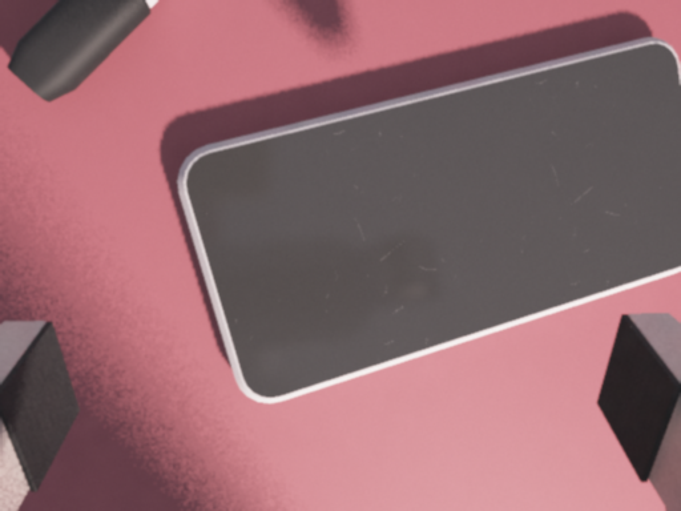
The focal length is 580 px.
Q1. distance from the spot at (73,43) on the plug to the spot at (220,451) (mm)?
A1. about 110mm

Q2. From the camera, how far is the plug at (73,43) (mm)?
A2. about 126mm

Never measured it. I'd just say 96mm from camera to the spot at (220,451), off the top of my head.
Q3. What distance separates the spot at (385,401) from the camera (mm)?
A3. about 169mm

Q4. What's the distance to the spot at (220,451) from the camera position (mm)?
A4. about 160mm

